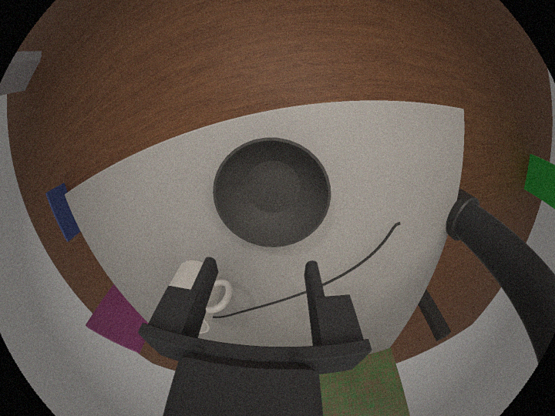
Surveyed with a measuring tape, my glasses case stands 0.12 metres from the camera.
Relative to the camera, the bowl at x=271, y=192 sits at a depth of 0.22 metres.
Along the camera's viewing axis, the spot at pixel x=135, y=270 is 0.31 metres out.
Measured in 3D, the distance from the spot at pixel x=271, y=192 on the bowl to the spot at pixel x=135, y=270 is 0.35 metres.
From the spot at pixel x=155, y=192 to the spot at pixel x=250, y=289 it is 0.22 metres.
